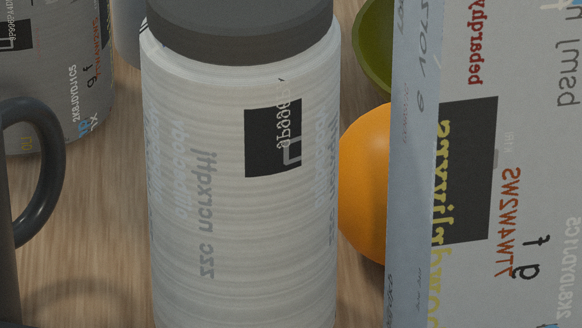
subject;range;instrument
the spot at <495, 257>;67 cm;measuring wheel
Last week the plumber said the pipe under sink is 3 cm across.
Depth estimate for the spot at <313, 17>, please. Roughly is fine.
66 cm
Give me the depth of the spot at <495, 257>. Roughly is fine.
67 cm
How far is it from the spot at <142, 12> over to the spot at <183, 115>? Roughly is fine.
23 cm
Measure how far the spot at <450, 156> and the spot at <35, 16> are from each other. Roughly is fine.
24 cm
